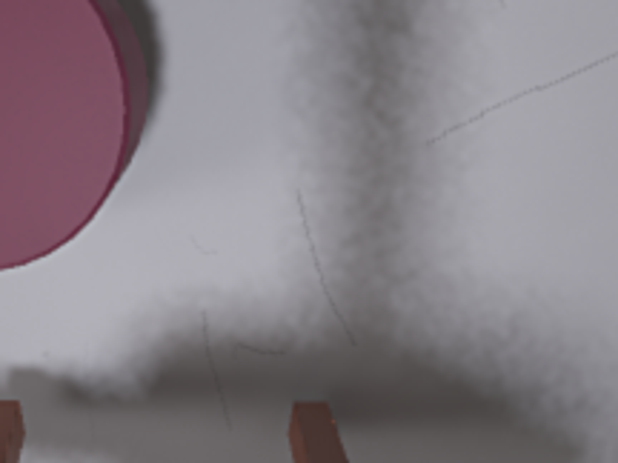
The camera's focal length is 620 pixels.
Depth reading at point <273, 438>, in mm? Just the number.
117
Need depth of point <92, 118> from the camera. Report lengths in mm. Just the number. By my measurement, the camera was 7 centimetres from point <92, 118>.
70
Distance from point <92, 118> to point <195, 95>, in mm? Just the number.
24
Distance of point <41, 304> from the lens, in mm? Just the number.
98
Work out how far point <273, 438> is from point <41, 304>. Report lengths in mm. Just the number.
47
